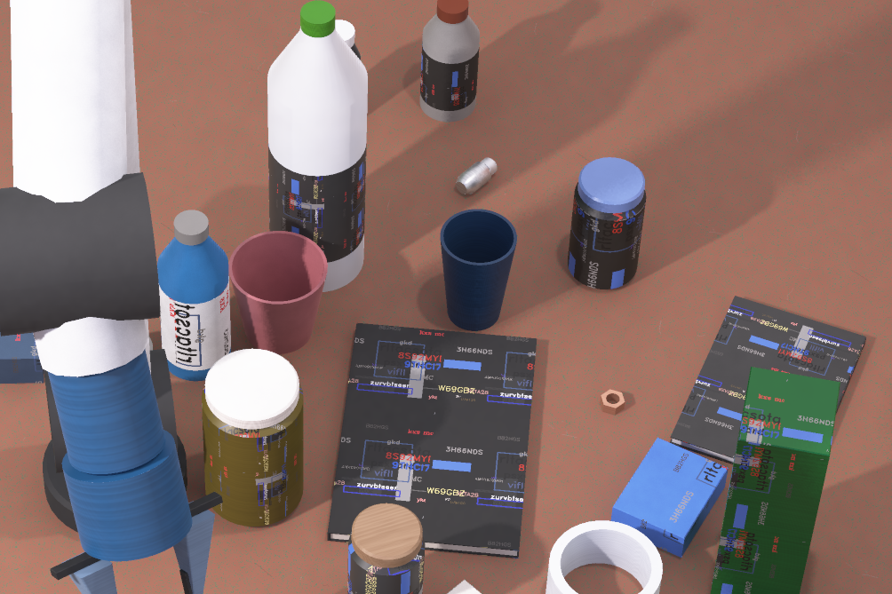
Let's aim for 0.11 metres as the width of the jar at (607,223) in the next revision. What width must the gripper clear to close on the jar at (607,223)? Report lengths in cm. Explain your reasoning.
Depth ≈ 261.1 cm
Opposite edges: (571, 219), (641, 226)
Apparent size = √((641 - 571)² + (226 - 219)²) = 70 px
Focal length ≈ 2880 px
Physical size = depth × apparent size / focal length = 261.1 × 70 / 2880 = 6.3 cm
